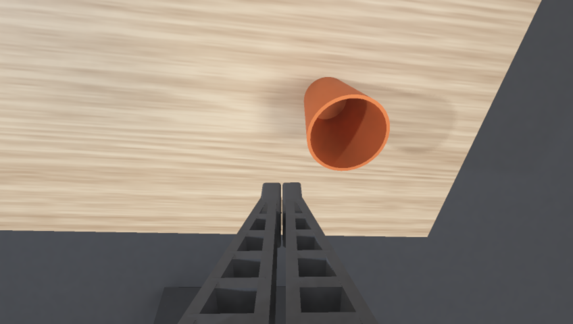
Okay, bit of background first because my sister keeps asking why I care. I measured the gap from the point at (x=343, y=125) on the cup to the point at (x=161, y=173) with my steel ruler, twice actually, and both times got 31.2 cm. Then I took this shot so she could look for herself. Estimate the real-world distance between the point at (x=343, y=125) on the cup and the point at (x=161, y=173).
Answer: 31.2 cm.
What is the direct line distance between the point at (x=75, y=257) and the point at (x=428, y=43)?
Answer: Approx. 217.7 cm.
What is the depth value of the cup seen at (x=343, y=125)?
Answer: Approx. 44.3 cm.
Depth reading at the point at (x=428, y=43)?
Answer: Approx. 43 cm.
